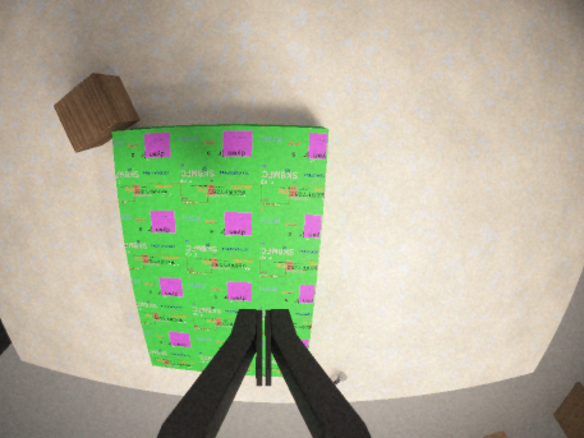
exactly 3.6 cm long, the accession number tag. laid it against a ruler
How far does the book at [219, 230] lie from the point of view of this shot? 22.7 cm.
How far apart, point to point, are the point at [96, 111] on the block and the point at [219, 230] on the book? 12.6 cm.
